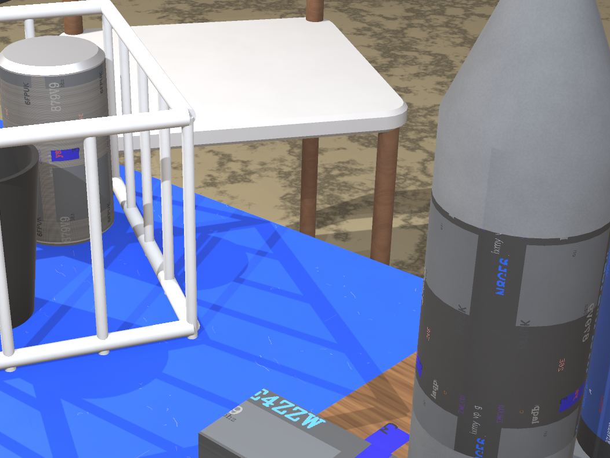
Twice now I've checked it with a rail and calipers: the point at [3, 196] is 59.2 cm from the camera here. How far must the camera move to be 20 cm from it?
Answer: 39.2 cm.
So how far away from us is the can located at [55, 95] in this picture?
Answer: 67.5 cm.
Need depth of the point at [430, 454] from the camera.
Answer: 50.5 cm.
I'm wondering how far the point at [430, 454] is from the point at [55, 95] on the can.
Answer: 32.3 cm.
